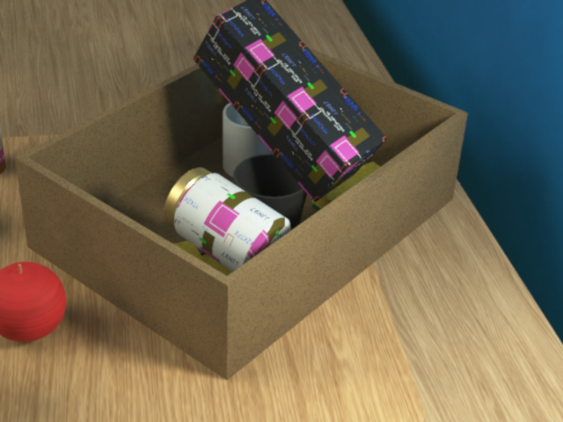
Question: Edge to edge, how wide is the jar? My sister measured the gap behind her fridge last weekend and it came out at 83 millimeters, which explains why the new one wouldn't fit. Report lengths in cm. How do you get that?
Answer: Distance from the camera ≈ 101.5 cm
Edge pixels: (202, 250), (244, 191)
Size in the image = √((244 - 202)² + (250 - 191)²) = 72 px
Focal length ≈ 1020 px
True size = distance from the camera · size in the image / focal length = 101.5 · 72 / 1020 = 7.2 cm
